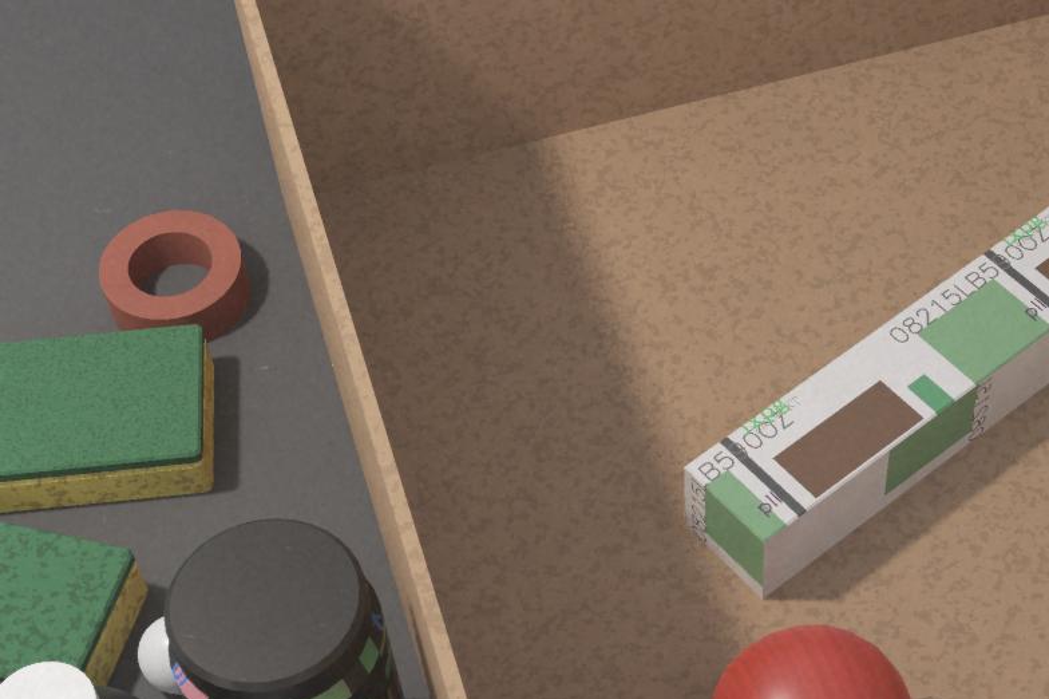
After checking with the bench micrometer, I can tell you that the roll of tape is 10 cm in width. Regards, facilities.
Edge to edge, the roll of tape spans 10 cm.
